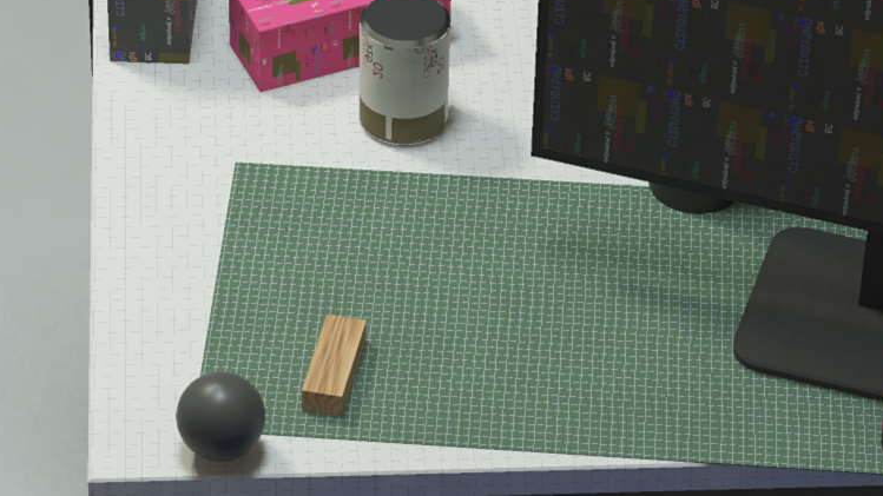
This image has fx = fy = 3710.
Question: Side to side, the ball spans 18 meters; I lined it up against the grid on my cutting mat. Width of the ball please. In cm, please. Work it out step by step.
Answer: 18 meters can't be right, so I'll go by the picture.
Depth ~ 273.4 cm
Edges: (176, 416), (264, 416)
Size in pixels = 264 - 176 = 88 px
Real size = depth * size in pixels / focal length = 273.4 * 88 / 3710 = 6.5 cm
